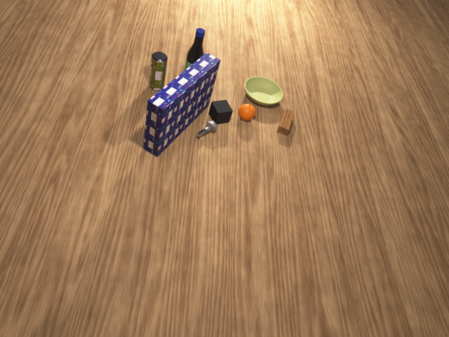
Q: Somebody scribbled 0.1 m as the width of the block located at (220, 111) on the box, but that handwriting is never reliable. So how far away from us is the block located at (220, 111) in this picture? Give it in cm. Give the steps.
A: Actual size ≈ 8.7 cm
Edge pixels: (208, 113), (232, 110)
Size in pixels = √((232 - 208)² + (113 - 110)²) = 24 px
Focal length ≈ 360 px
Depth = focal length · actual size / size in pixels = 360 · 8.7 / 24 = 130.5 cm
